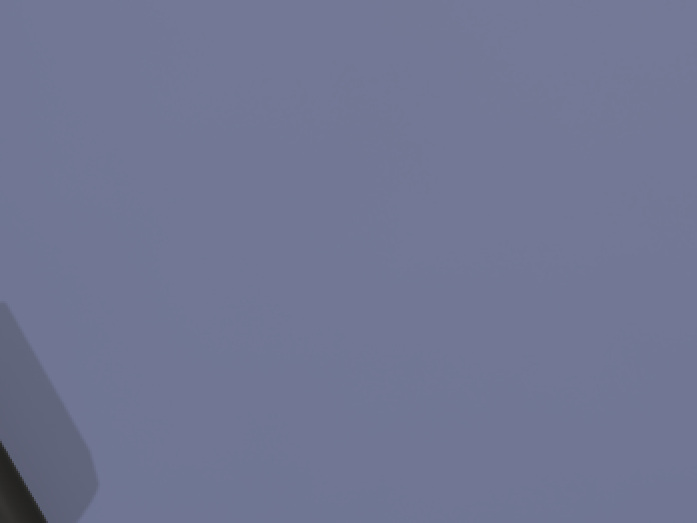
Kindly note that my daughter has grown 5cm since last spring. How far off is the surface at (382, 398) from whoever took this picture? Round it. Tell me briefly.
Estimated at 21cm.
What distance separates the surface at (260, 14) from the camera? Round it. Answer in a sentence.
The surface at (260, 14) sits about 20cm away.
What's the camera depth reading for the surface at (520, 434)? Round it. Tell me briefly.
21cm.
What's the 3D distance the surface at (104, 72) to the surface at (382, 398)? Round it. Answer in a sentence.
It comes to 8cm.
